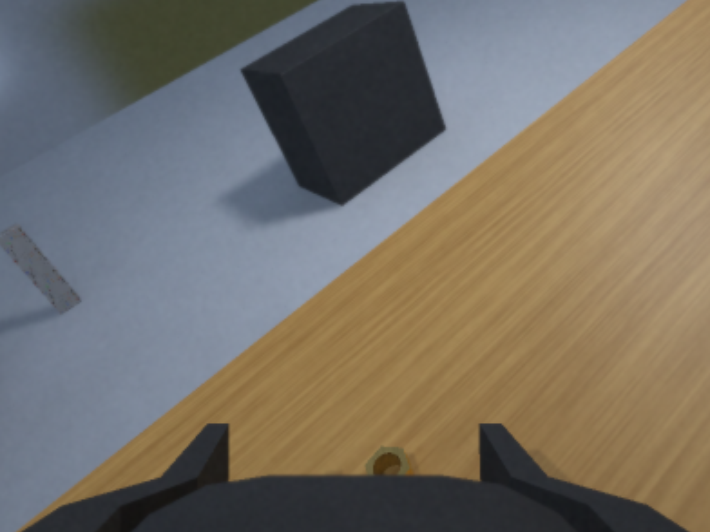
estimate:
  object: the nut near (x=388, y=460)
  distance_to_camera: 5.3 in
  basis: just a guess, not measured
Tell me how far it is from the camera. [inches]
7.2
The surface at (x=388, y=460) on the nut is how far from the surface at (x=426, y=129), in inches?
71.1
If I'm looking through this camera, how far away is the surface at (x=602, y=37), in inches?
80.8
